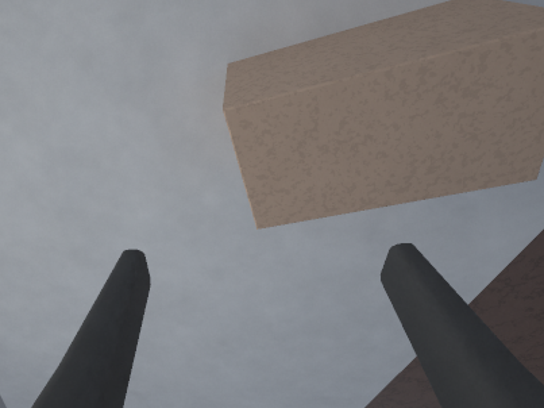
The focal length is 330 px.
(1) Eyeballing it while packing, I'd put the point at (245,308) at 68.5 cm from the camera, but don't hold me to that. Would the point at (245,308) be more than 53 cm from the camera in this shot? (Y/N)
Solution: N
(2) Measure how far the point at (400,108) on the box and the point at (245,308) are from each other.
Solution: Close to 26.6 cm.
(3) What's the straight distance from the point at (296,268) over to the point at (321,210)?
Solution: Estimated: 15.1 cm.
